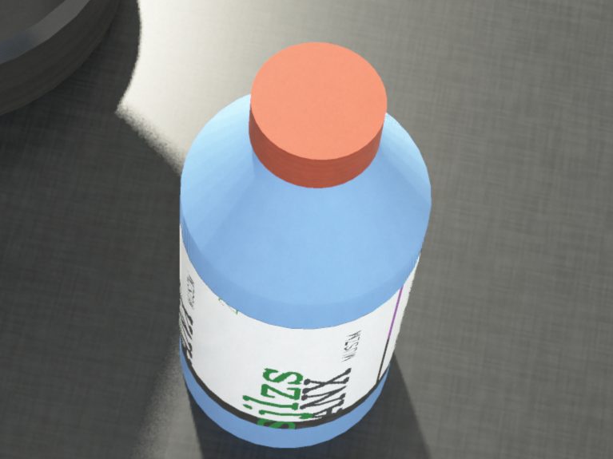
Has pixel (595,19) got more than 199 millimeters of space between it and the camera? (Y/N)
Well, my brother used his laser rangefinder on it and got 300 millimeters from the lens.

Y

